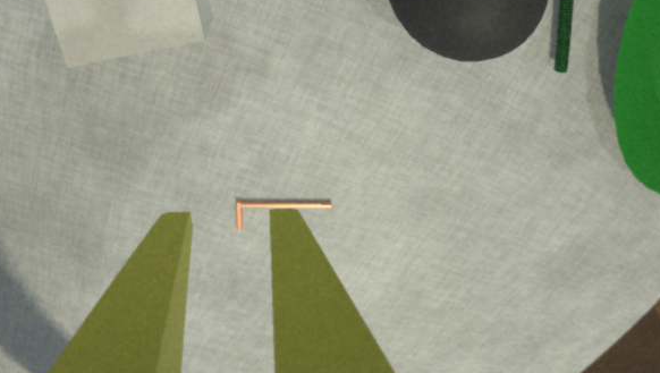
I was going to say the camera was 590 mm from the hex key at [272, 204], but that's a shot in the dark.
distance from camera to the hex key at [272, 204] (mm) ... 277
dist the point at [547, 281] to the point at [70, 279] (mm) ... 349
